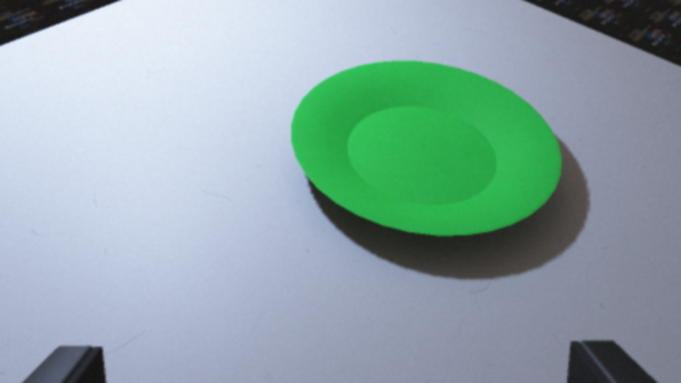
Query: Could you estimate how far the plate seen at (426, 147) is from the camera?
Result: Approx. 47.3 cm
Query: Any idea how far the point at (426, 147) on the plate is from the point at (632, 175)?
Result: Approx. 15.3 cm
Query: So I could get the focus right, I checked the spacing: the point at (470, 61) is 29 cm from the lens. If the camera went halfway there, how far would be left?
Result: 14.5 cm
